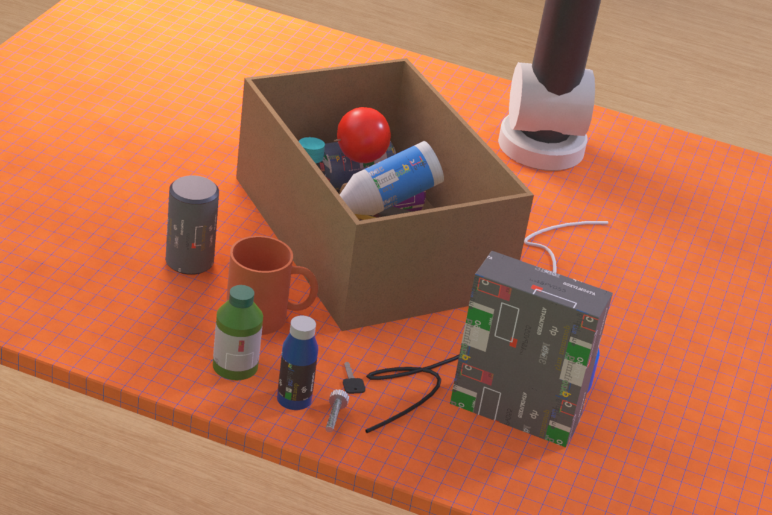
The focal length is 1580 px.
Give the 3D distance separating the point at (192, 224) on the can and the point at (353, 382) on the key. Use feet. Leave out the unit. 1
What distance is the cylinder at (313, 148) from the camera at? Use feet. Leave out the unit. 7.4
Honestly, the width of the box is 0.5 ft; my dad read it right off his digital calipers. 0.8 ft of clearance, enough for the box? yes
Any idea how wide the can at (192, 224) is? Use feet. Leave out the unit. 0.2
